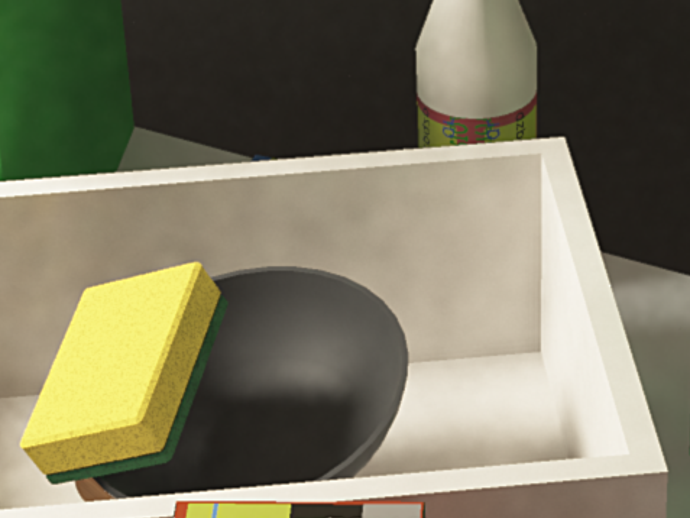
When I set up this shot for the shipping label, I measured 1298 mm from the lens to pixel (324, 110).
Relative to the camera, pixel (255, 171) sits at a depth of 891 mm.
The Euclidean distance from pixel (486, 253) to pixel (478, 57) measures 72 mm.
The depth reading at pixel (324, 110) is 1298 mm.
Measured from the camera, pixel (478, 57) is 911 mm away.
